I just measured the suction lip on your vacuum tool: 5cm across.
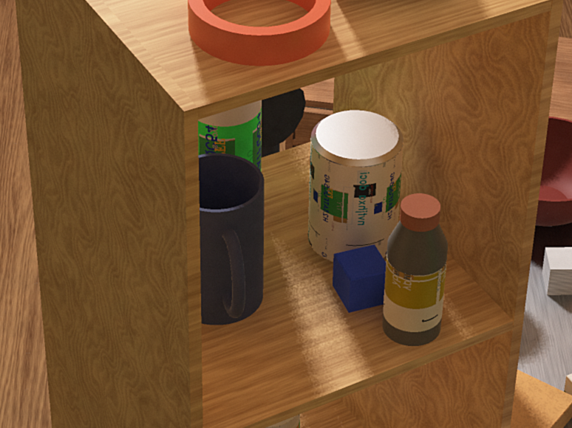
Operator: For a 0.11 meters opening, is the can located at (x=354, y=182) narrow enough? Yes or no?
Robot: yes
